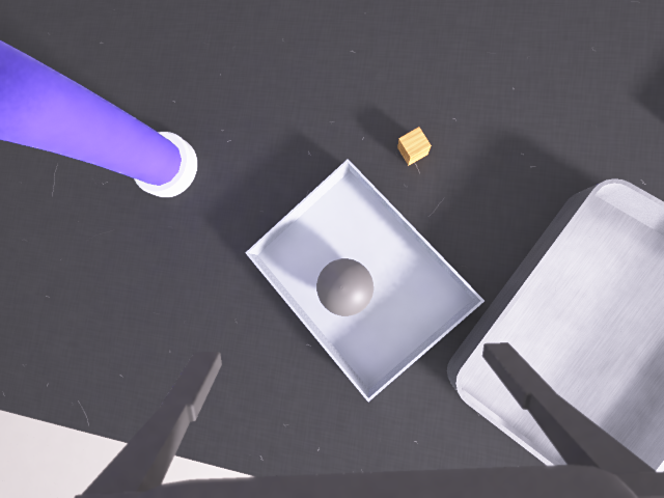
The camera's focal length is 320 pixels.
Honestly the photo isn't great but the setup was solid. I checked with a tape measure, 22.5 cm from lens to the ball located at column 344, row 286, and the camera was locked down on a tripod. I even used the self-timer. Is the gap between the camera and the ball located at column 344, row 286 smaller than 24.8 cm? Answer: Yes.
